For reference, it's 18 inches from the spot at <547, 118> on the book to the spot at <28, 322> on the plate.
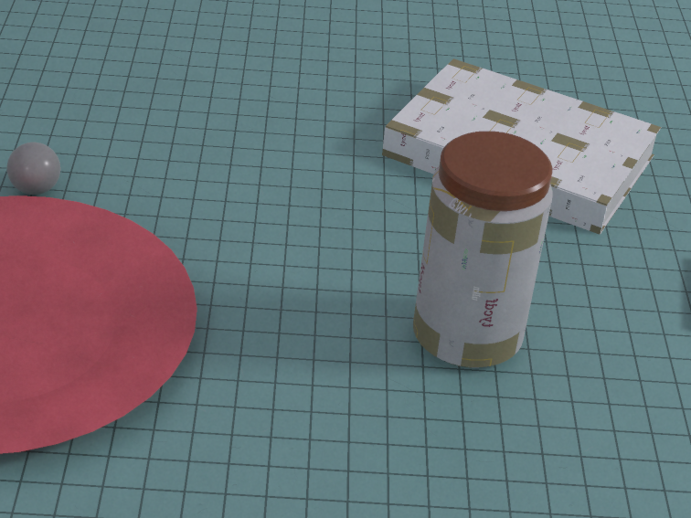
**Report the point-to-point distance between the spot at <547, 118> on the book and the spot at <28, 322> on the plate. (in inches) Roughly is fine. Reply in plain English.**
Straight line: 18 inches.

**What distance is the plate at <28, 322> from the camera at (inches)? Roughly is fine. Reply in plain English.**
It's 36 inches away.

